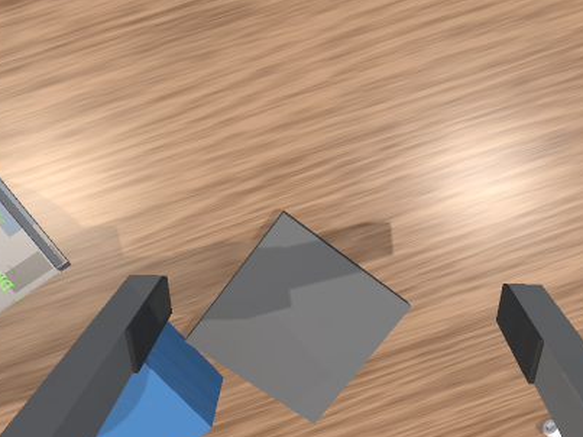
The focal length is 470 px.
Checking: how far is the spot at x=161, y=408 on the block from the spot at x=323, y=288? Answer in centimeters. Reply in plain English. Just about 8.1 cm.
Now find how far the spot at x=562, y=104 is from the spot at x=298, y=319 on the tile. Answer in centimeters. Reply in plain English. The distance is about 15.3 cm.
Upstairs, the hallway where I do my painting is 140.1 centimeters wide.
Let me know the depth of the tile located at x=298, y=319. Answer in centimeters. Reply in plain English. I'd say 21.3 cm.
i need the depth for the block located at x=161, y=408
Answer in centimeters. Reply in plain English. The camera is 18.5 cm from the block located at x=161, y=408.
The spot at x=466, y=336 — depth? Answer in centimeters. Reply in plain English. Looks like 22.4 cm.
